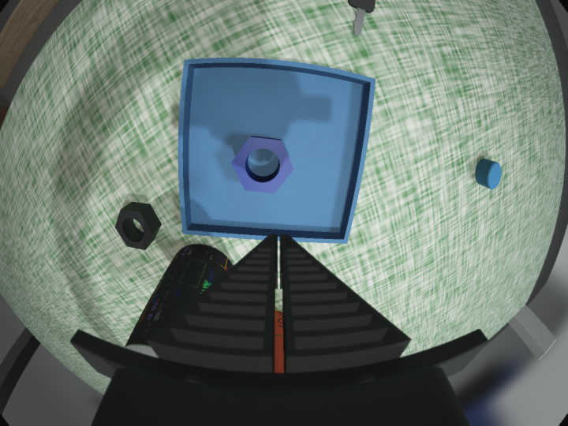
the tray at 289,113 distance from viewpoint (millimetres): 153
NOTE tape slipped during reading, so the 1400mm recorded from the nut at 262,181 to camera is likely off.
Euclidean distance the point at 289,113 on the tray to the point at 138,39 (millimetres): 158
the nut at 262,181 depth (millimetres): 156
